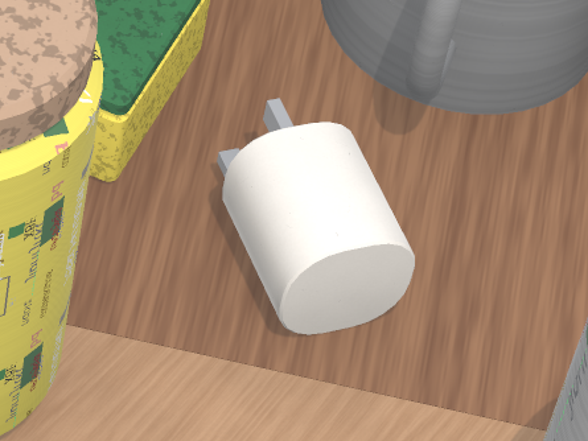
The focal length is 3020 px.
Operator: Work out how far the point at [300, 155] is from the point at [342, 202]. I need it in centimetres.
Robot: Roughly 2 cm.
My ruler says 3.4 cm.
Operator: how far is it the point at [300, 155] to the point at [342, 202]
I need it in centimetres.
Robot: 3.4 cm.
